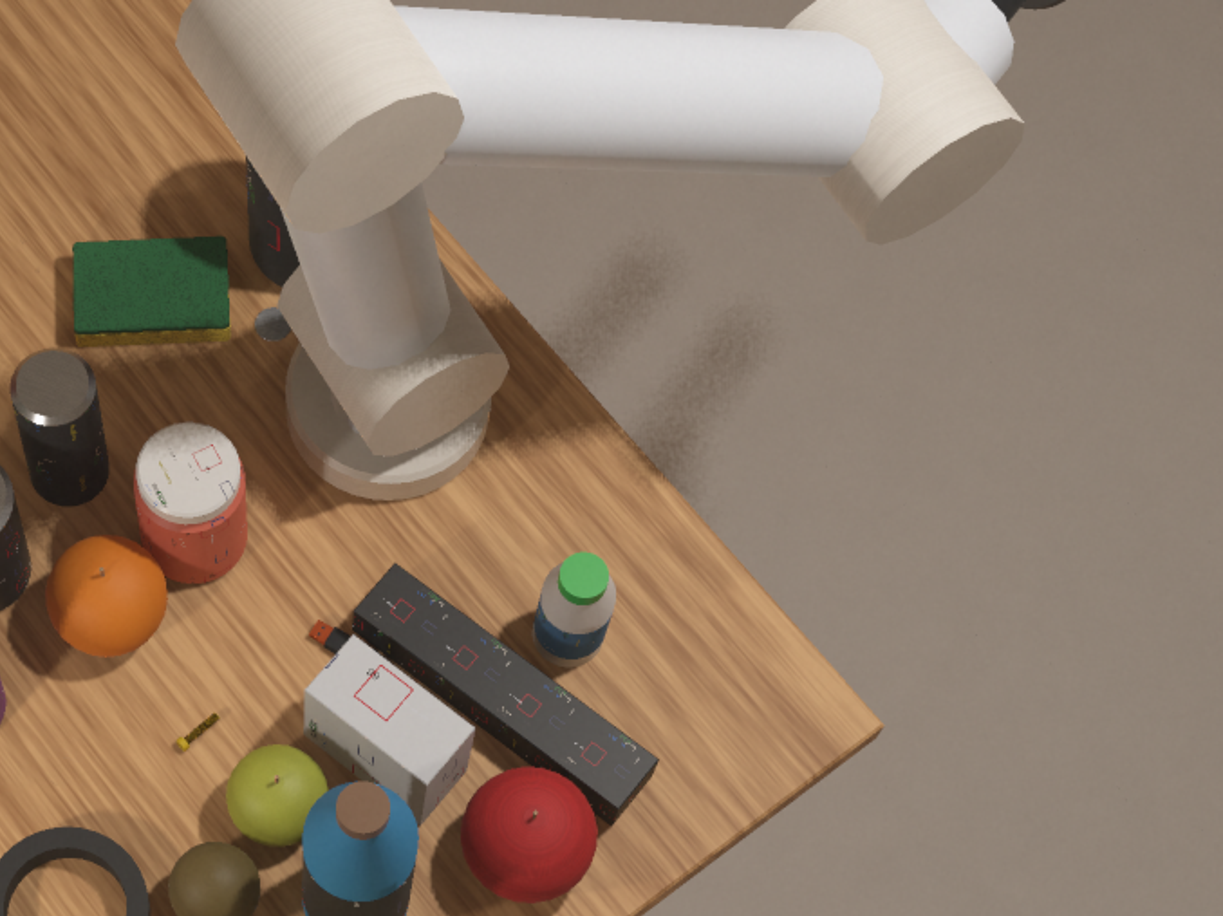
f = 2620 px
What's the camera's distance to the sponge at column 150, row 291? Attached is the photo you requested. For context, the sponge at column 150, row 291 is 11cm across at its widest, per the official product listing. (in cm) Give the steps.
Physical size = 11.0 cm (given)
Edges: (75, 294), (228, 288)
Size in pixels = sqrt((228 - 75)^2 + (294 - 288)^2) = 153 px
Distance from the camera = focal length * physical size / size in pixels = 2620 * 11.0 / 153 = 188.4 cm
